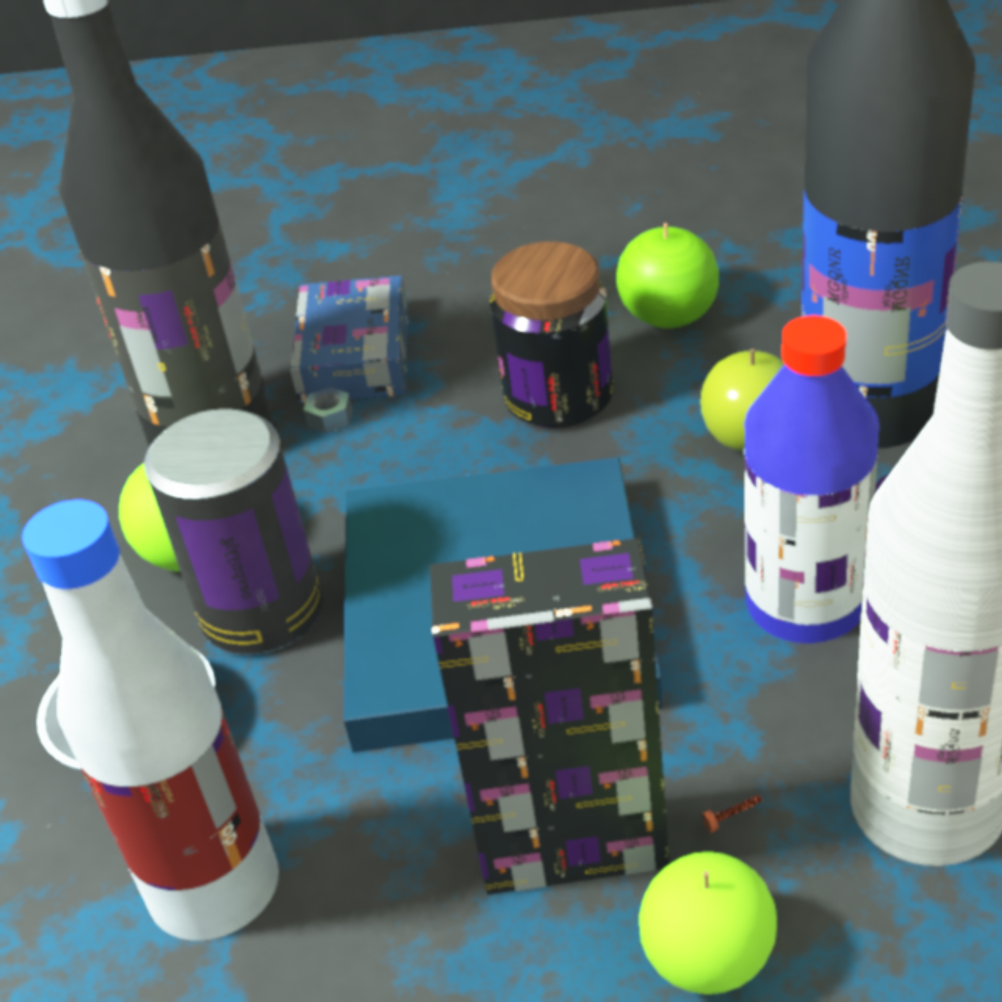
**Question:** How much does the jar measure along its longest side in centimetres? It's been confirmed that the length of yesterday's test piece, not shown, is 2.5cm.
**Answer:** 11 centimeters.

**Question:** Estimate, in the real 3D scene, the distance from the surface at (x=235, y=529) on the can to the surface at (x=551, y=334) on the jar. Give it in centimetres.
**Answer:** 23 centimeters.

